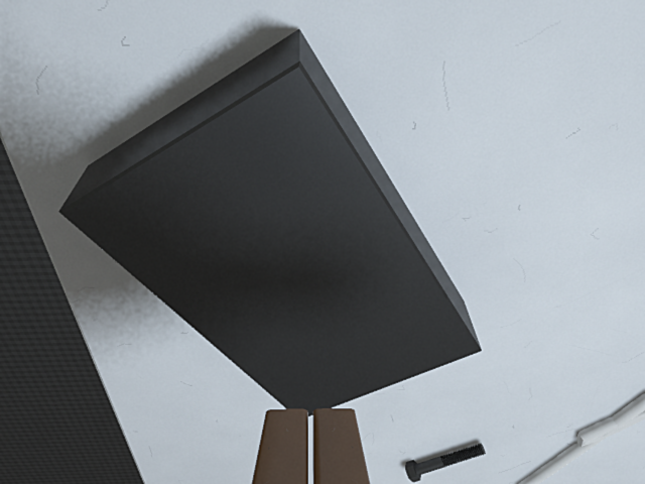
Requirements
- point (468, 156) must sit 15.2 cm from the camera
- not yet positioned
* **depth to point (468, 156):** 16 cm
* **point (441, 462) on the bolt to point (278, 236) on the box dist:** 18.6 cm
